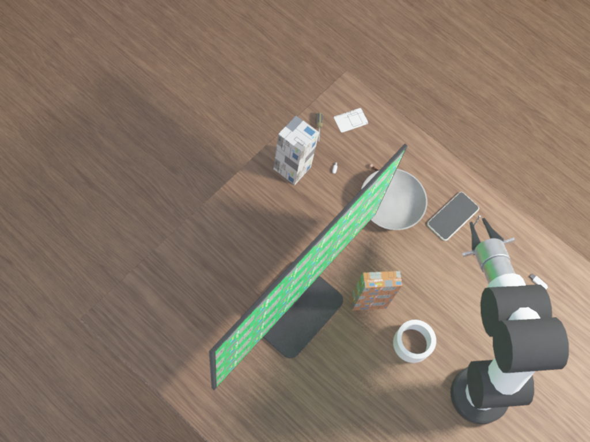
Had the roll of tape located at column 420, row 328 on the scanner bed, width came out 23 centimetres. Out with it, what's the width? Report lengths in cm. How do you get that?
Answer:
True span = 23.0 cm (as stated)
No estimate is needed, so the answer is 23.0 cm.
